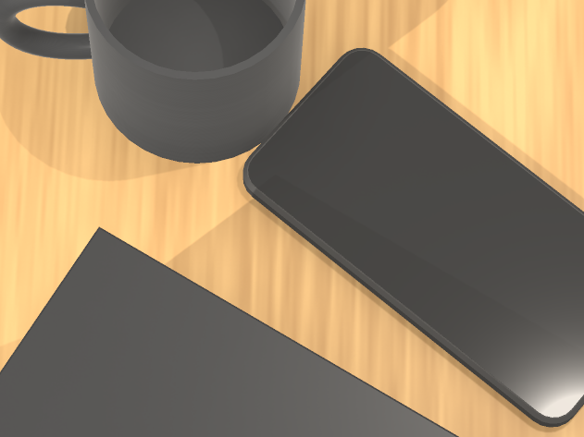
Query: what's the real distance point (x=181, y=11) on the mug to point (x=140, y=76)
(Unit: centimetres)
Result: Roughly 9 cm.
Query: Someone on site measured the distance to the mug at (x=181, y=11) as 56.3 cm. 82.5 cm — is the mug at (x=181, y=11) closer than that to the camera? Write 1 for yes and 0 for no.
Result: 1
